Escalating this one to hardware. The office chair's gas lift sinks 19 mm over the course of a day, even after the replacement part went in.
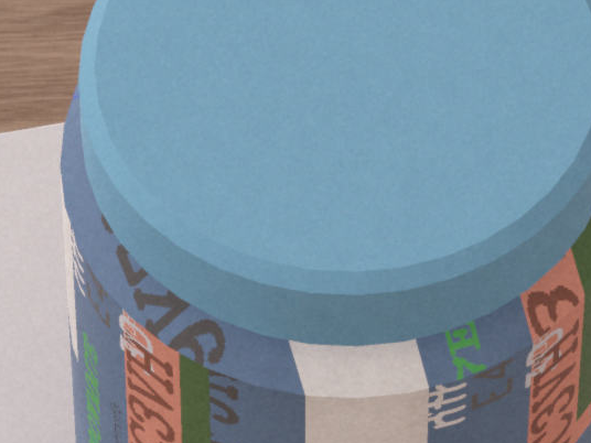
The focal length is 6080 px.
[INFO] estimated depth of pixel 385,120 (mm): 737
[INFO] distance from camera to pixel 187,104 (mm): 739
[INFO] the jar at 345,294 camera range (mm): 725
